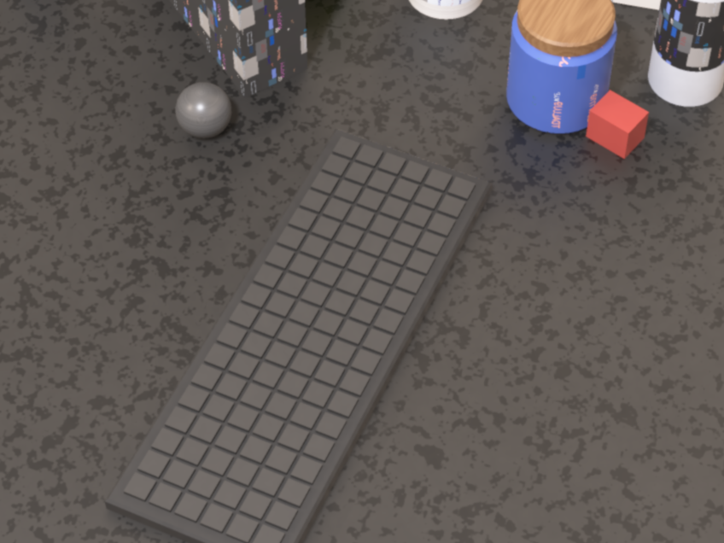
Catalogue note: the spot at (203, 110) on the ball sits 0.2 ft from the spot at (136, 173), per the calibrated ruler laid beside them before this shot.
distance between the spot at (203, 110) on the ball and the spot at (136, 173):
0.2 ft
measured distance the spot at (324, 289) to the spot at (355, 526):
0.5 ft
